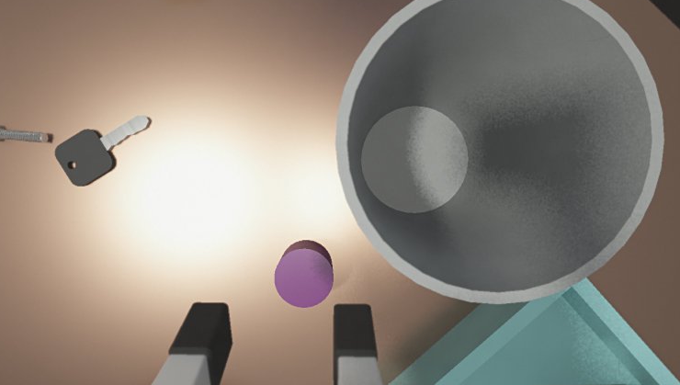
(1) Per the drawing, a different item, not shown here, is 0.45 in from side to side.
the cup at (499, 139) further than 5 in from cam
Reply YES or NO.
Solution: YES
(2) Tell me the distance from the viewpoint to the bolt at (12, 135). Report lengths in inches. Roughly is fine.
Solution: The range from the camera to the bolt at (12, 135) is 7 in.
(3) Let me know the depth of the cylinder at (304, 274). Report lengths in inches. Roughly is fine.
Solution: Relative to the camera, the cylinder at (304, 274) sits at a depth of 7 in.
